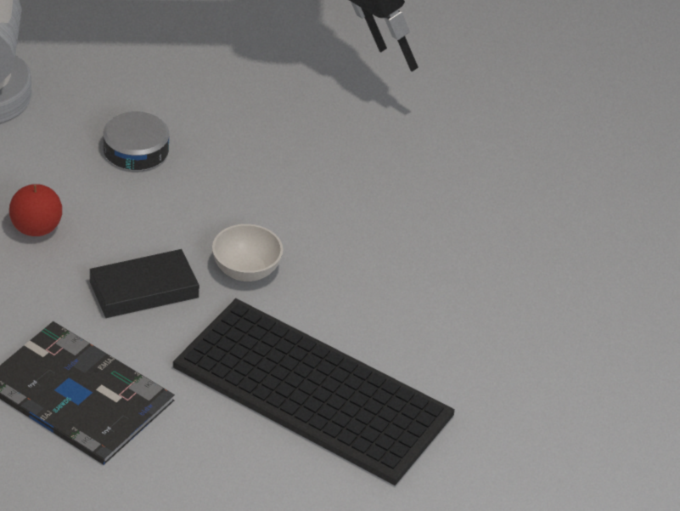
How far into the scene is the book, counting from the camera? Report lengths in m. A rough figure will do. I'd estimate 2.5 metres.
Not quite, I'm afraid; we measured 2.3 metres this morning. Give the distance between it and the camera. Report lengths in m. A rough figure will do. Using the given value, 2.3 metres.
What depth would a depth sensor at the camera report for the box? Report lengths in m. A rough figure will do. That's 2.4 metres.
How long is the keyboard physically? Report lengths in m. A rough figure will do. 0.3 metres end to end.
